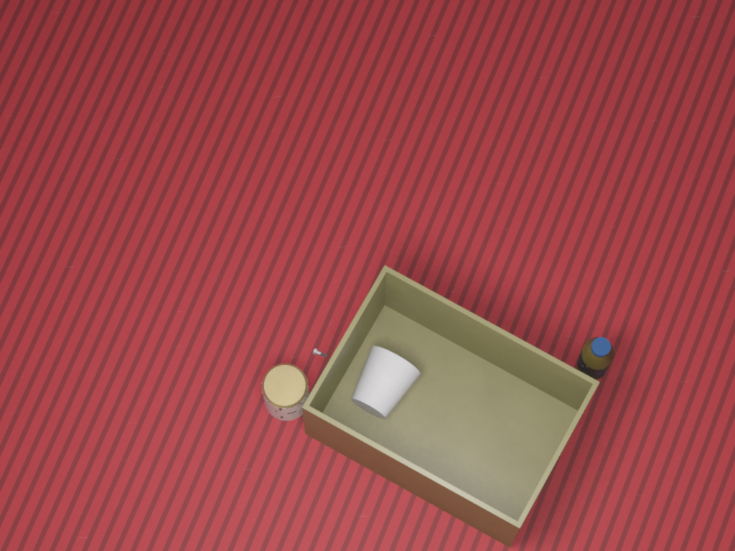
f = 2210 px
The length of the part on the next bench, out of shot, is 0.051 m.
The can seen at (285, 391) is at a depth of 3.51 m.
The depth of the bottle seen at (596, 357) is 3.52 m.
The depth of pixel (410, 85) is 3.76 m.
